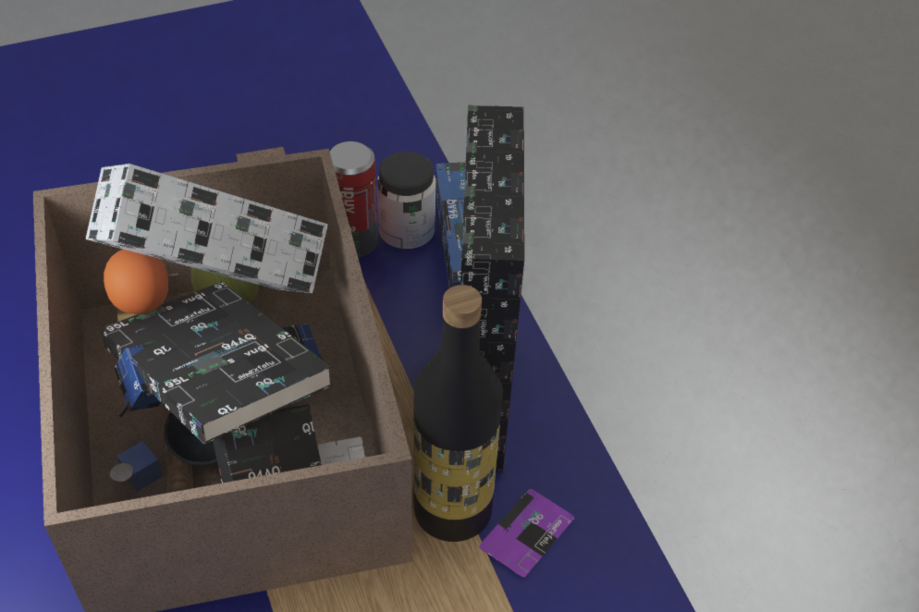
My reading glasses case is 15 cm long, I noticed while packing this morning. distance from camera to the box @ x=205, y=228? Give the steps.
True span ~ 21.3 cm
Edges: (95, 198), (320, 257)
Span in pixels = sqrt((320 - 95)**2 + (257 - 198)**2) = 233 px
Focal length ~ 1180 px
Depth = focal length * true span / span in pixels = 1180 * 21.3 / 233 = 107.9 cm
